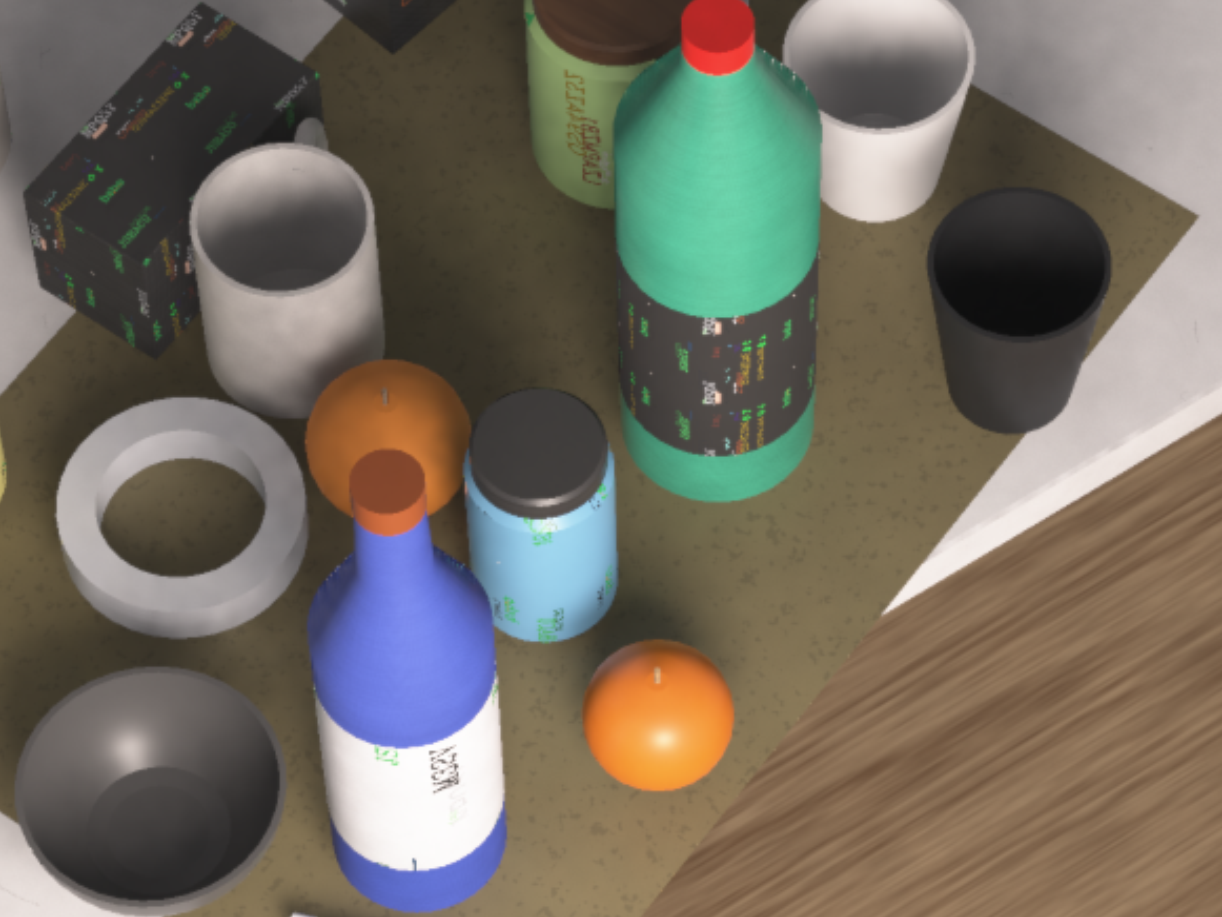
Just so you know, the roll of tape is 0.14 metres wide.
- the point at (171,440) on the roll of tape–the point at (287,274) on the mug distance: 0.14 metres
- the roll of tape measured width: 0.14 metres
